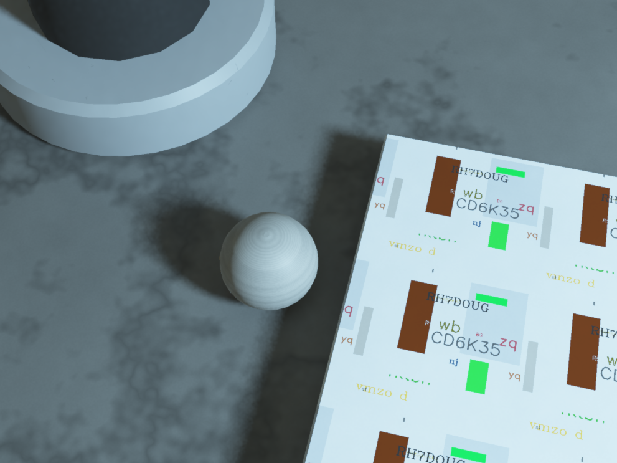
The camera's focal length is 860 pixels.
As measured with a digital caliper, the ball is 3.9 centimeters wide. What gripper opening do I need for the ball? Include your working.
Actual span ≈ 3.9 cm (your figure)
There's nothing to calculate: the width is 3.9 cm.
